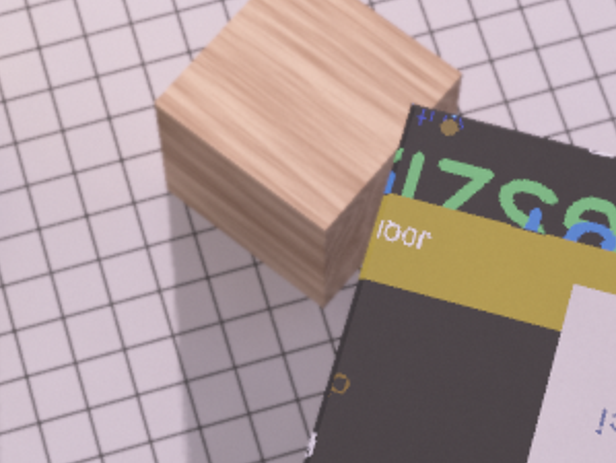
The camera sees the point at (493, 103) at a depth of 19 inches.
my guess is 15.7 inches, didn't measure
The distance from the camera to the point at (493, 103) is 19 inches.
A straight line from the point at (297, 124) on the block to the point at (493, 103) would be 2.5 inches long.
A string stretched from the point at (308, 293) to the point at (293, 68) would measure 2 inches.
